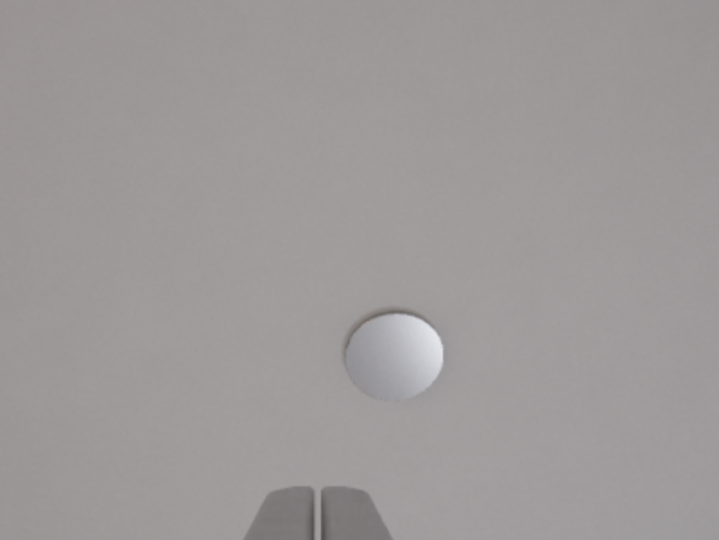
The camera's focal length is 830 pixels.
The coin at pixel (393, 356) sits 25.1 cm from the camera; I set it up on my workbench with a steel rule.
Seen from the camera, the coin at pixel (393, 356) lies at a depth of 25.1 cm.
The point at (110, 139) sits 22.2 cm from the camera.
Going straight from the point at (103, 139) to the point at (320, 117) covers 5.9 cm.
